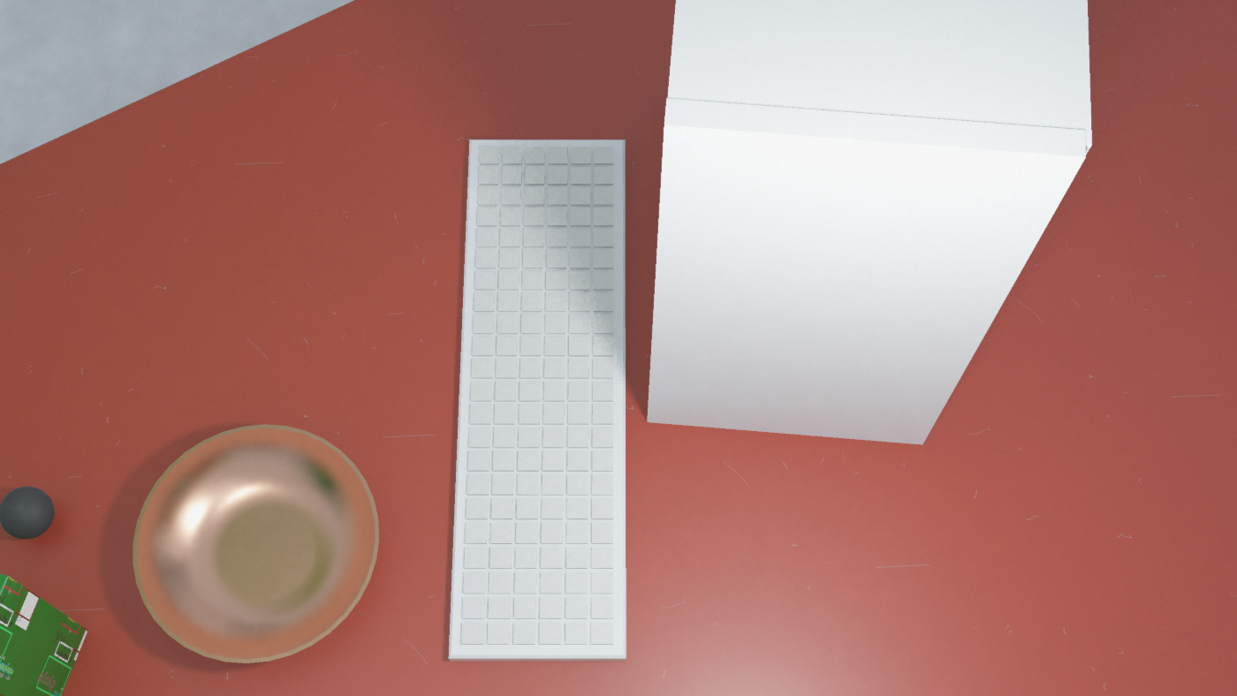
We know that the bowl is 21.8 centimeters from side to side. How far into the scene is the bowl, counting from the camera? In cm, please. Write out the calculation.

Actual size = 21.8 cm (as stated)
Edges: (166, 633), (344, 455)
Apparent size = √((344 - 166)² + (633 - 455)²) = 252 px
Focal length ≈ 1580 px
Distance = focal length × actual size / apparent size = 1580 × 21.8 / 252 = 136.7 cm
